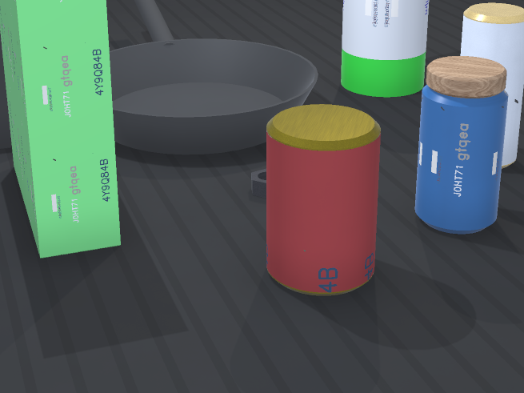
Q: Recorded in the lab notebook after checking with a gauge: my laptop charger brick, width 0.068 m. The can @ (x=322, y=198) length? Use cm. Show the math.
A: Distance ≈ 63.0 cm
Endpoints: (323, 104), (323, 295)
Apparent size = 295 - 104 = 191 px
Focal length ≈ 950 px
Real size = distance · apparent size / focal length = 63.0 · 191 / 950 = 12.7 cm
